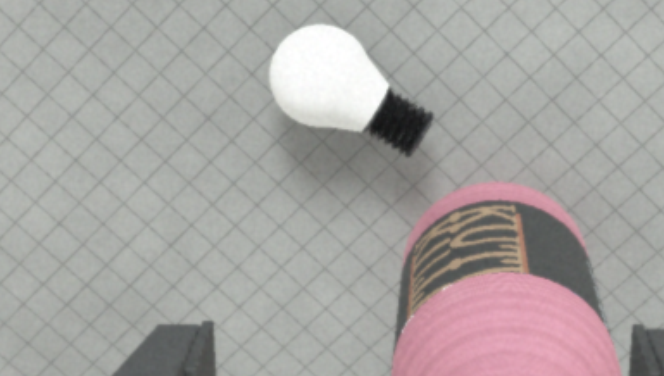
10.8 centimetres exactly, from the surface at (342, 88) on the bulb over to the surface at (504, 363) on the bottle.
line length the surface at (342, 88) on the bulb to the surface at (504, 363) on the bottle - 10.8 centimetres.
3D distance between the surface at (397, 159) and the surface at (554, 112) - 5.5 centimetres.
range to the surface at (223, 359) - 44.5 centimetres.
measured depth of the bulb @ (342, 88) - 37.8 centimetres.
